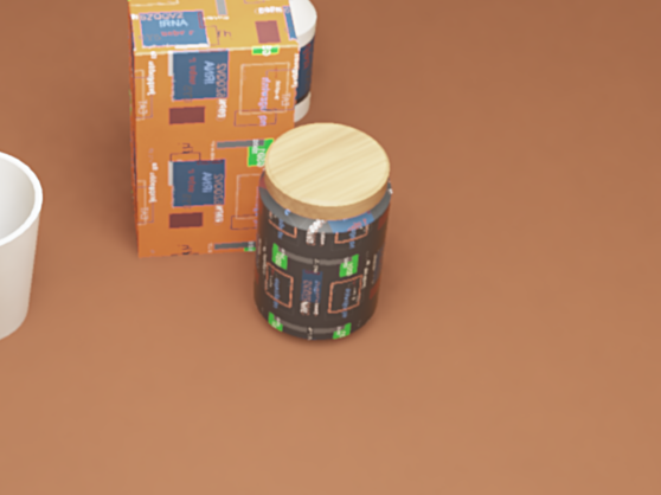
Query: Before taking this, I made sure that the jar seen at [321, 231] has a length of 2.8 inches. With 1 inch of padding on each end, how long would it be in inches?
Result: 4.8 inches.
